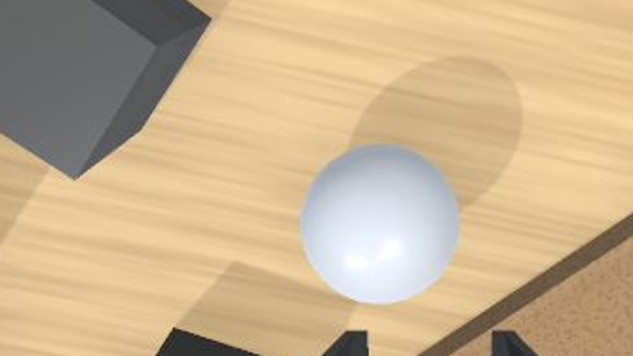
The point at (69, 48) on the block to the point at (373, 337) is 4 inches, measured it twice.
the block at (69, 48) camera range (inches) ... 5
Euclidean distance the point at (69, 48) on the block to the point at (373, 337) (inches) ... 4
